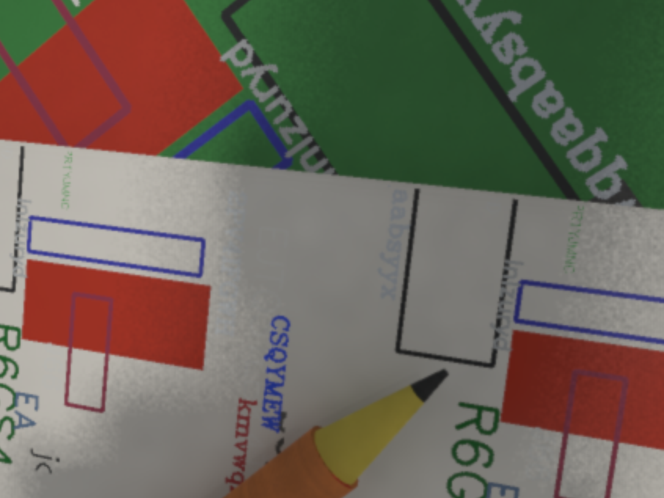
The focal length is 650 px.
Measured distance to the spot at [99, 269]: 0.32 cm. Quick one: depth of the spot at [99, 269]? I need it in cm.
It looks closer to 15.2 cm, so I'd double-check that 0.32 cm.
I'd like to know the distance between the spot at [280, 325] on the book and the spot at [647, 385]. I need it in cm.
7.6 cm
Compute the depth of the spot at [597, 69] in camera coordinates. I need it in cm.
14.1 cm
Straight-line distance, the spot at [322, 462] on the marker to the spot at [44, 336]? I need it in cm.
7.5 cm
